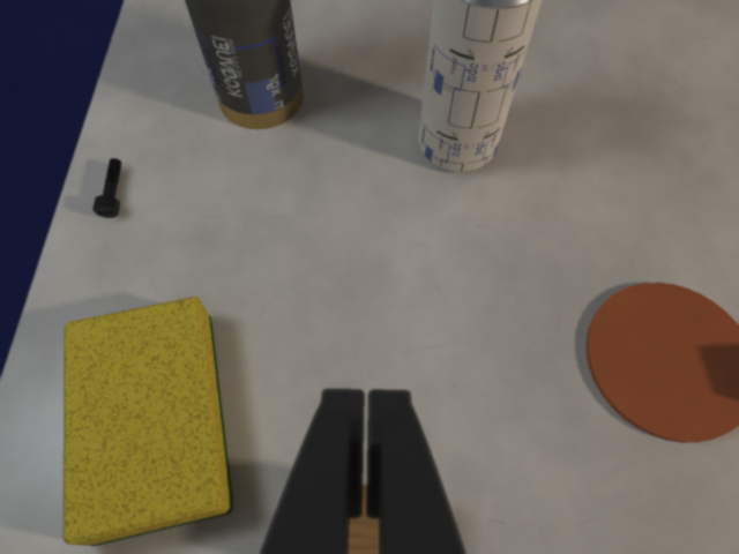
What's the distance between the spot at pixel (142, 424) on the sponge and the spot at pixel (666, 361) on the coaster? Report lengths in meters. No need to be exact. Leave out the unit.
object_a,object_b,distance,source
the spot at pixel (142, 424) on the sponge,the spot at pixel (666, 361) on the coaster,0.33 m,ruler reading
0.33
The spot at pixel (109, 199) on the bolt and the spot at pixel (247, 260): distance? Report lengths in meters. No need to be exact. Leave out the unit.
0.11
